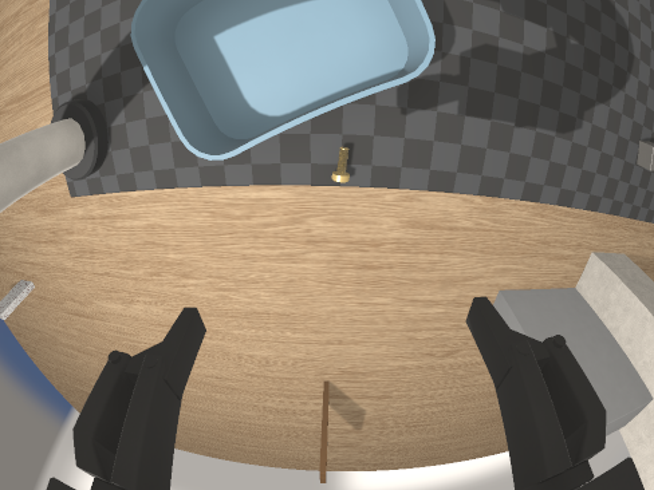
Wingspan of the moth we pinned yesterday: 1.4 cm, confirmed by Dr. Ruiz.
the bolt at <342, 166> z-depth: 24.1 cm.
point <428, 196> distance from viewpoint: 120.7 cm.
